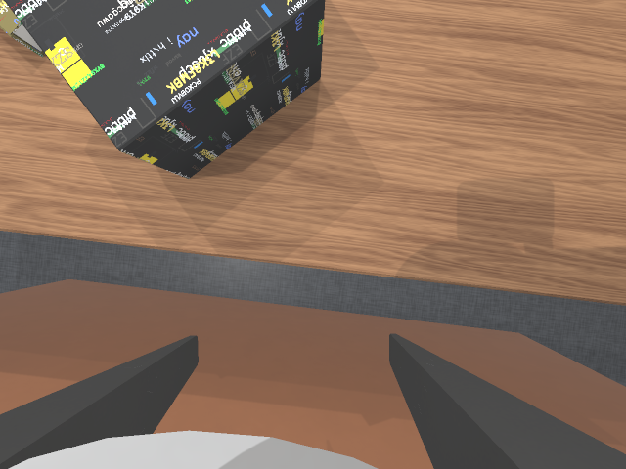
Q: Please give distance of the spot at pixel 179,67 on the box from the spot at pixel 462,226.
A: 185 millimetres
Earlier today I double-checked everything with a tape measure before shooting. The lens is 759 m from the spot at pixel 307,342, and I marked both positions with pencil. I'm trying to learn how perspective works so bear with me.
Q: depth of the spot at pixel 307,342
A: Roughly 759 millimetres. The 759 m figure must have the wrong number or unit.
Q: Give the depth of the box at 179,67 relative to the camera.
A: 119 millimetres
